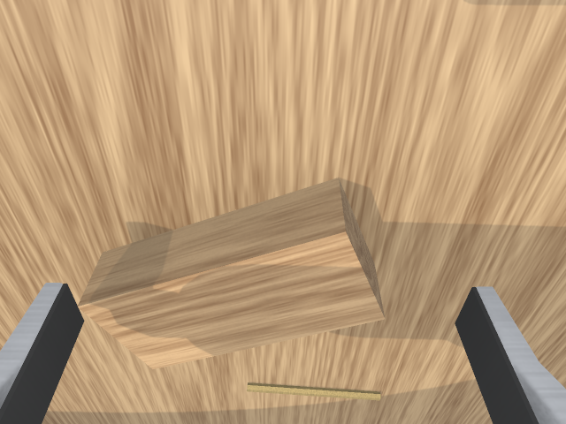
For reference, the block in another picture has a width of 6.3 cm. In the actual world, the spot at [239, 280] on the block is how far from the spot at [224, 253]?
Around 0.8 cm
